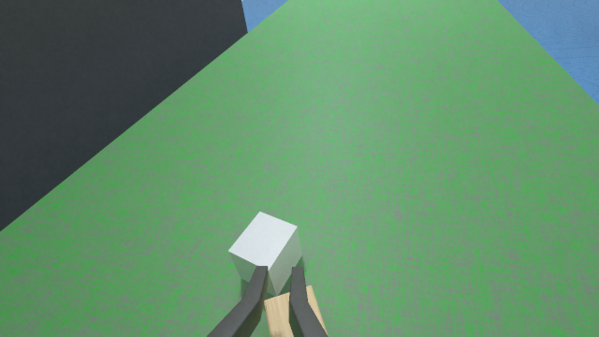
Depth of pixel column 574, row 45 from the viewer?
198.8 cm.
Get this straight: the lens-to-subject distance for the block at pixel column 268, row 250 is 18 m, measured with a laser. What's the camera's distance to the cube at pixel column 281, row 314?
15.3 cm.
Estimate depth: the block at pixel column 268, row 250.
It looks closer to 17.6 cm, so I'd double-check that 18 m.
